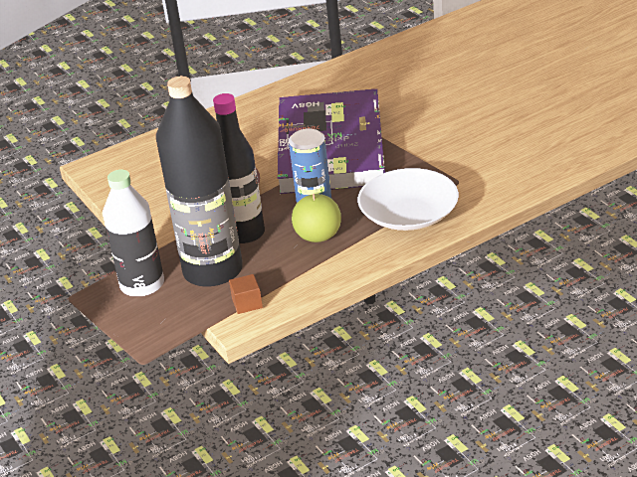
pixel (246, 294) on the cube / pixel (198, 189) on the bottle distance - 0.16 m
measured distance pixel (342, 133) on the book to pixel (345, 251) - 0.27 m
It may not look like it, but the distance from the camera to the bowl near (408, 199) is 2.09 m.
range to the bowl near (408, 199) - 2.09 m
